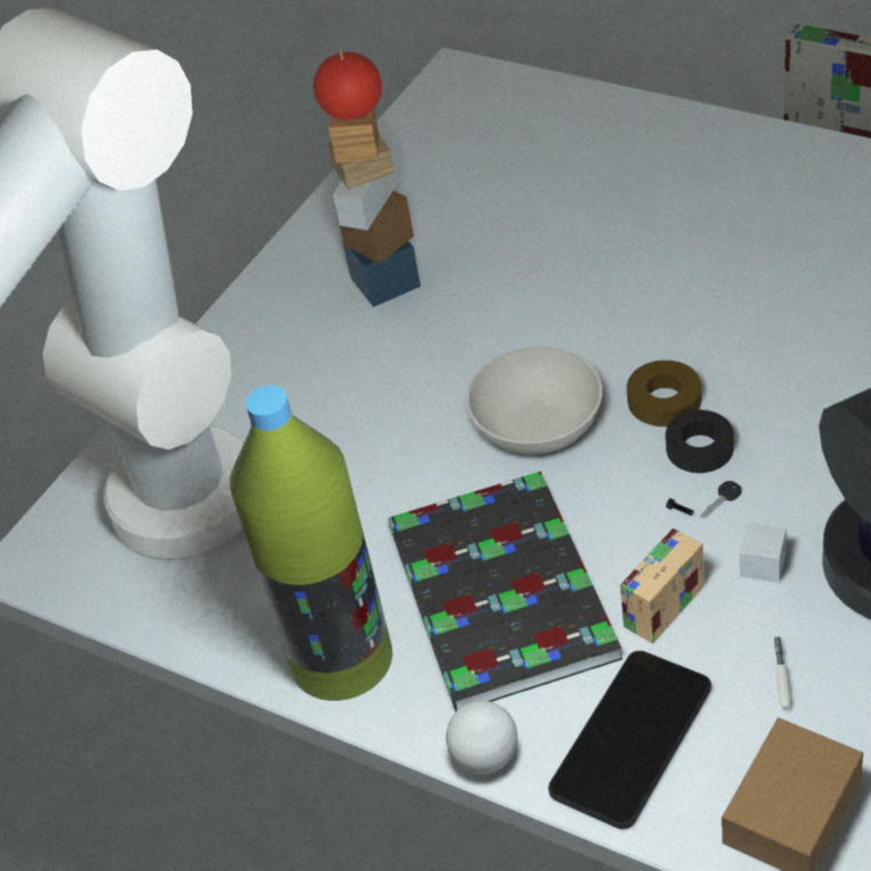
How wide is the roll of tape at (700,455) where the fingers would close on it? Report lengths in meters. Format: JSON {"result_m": 0.06}
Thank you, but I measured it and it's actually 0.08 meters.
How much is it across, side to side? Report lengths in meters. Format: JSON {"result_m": 0.08}
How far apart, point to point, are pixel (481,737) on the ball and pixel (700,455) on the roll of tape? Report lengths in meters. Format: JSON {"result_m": 0.48}
